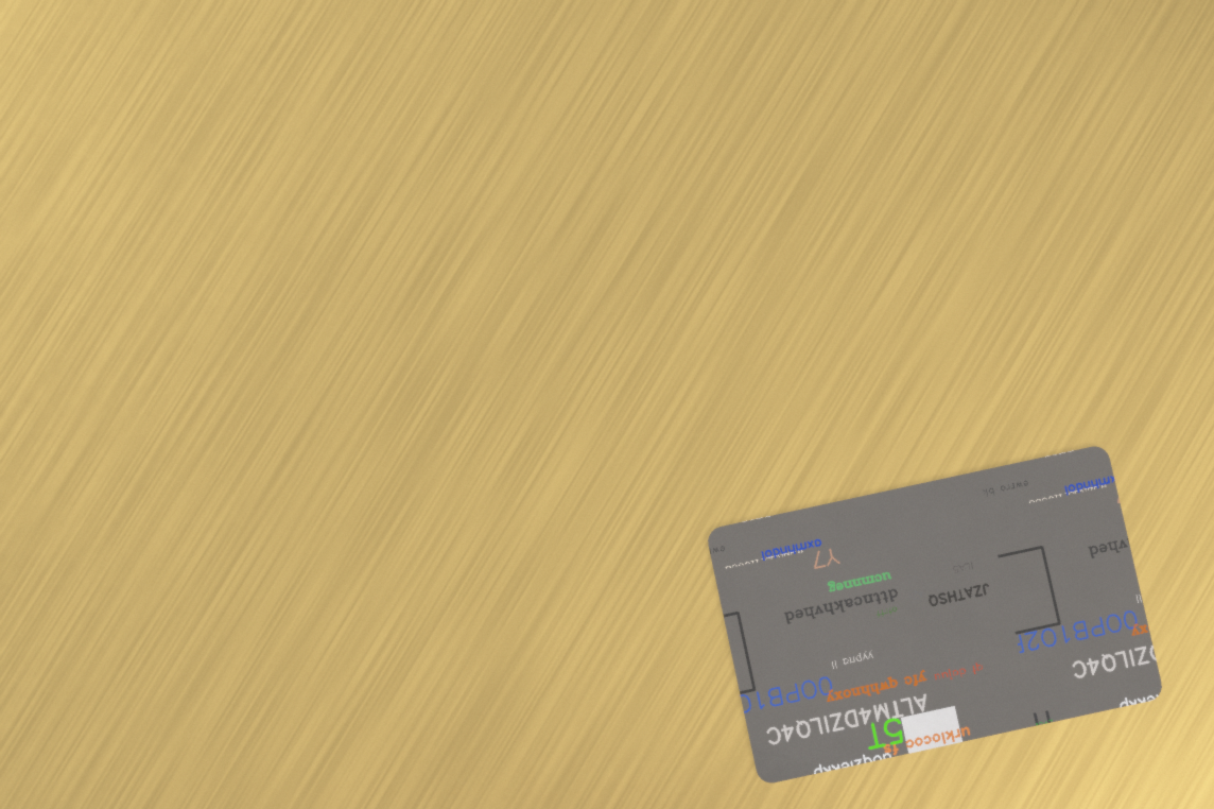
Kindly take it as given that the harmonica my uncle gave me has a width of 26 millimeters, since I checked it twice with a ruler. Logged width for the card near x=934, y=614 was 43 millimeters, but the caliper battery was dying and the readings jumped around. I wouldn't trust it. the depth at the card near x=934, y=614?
The card near x=934, y=614 sits about 372 millimeters away.
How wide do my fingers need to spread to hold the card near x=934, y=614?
Just about 54 millimeters.
